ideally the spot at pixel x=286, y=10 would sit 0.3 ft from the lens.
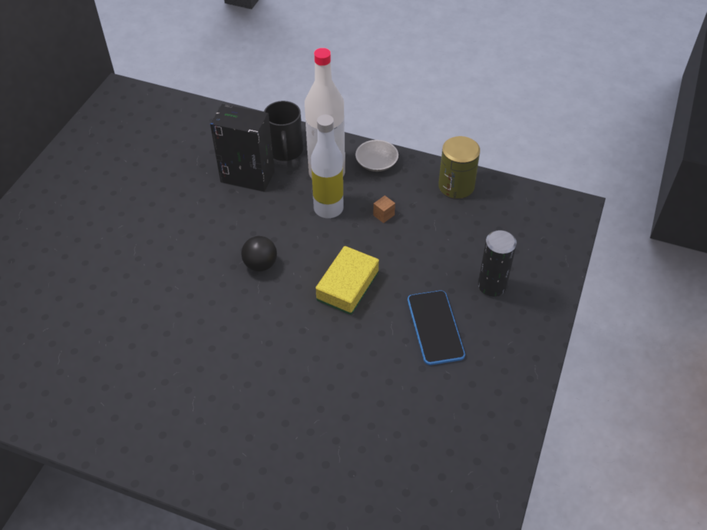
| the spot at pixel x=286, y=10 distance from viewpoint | 11.2 ft |
